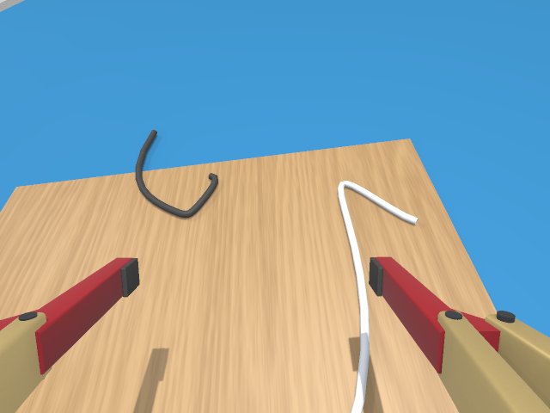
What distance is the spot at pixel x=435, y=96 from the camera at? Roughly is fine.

Approx. 0.37 metres.

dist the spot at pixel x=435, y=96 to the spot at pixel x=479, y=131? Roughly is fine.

Approx. 0.07 metres.

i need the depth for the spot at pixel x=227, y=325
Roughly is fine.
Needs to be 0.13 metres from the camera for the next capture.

Approx. 0.23 metres.

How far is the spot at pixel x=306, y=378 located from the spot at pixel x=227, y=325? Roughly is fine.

Approx. 0.06 metres.

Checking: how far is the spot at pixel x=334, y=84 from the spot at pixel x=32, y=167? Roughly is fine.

Approx. 0.35 metres.

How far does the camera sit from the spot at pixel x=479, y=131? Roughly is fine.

Approx. 0.33 metres.

